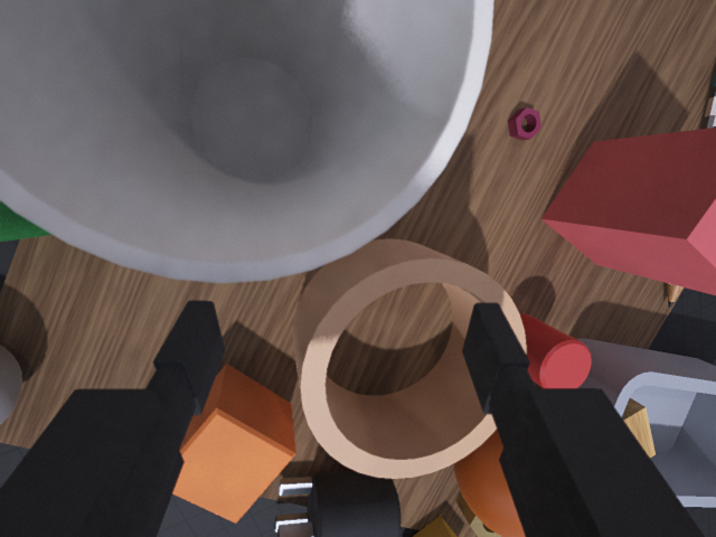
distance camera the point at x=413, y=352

It's roughly 19.8 centimeters from the lens.

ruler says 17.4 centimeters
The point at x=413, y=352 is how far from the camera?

17.4 centimeters from the camera.

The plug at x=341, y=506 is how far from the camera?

The depth is 15.4 centimeters.

